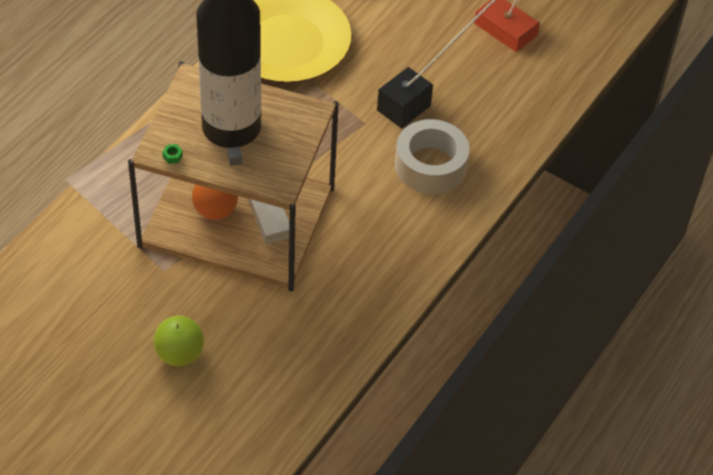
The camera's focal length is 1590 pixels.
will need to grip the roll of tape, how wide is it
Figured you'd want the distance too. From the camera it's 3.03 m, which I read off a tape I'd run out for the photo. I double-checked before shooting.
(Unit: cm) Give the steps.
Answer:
Distance ≈ 303.0 cm (given)
Endpoints: (396, 151), (466, 161)
Size in the image = √((466 - 396)² + (161 - 151)²) = 71 px
Actual size = distance × size in the image / focal length = 303.0 × 71 / 1590 = 13.5 cm
